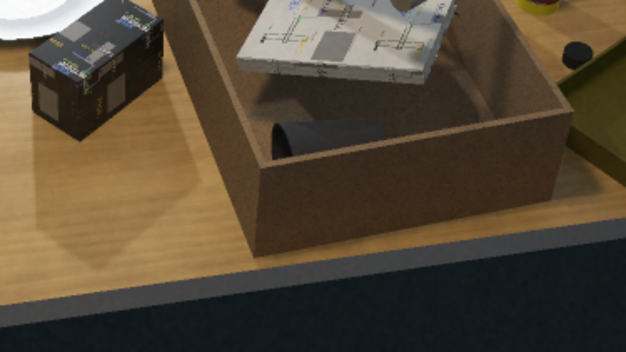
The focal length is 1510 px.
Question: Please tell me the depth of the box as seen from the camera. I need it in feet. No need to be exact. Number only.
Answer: 5

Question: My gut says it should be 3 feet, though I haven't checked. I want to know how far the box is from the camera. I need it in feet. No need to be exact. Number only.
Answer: 5

